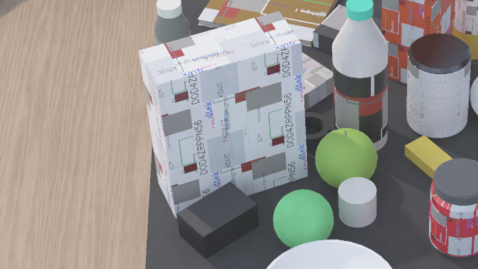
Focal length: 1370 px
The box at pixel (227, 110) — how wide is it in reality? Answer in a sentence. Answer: The box at pixel (227, 110) has a width of 0.17 meters.
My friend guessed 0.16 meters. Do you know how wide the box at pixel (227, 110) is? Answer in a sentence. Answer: In reality, the box at pixel (227, 110) is 0.17 meters wide.
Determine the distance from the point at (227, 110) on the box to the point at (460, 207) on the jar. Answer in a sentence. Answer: The segment joining the point at (227, 110) on the box and the point at (460, 207) on the jar has a length of 0.27 meters.
